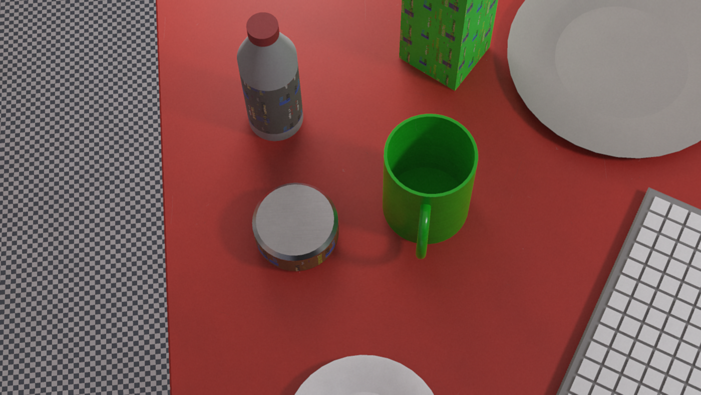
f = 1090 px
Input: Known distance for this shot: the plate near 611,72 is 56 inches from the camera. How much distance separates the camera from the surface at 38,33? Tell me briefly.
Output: Depth: 107.2 inches.
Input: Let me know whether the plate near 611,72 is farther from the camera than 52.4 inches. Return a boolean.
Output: True
